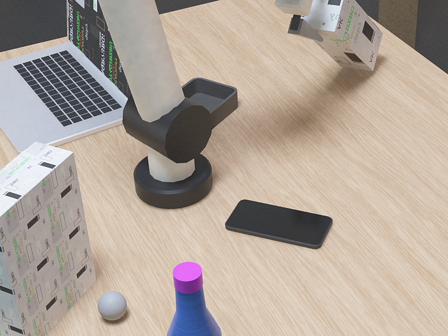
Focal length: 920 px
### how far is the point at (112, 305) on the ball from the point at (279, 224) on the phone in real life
roughly 29.1 centimetres

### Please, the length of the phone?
Estimated 14.9 centimetres.

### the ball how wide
3.8 centimetres, roughly.

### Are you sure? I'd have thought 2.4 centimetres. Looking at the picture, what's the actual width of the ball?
Somewhere near 3.8 centimetres.

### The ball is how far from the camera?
That's 119.1 centimetres.

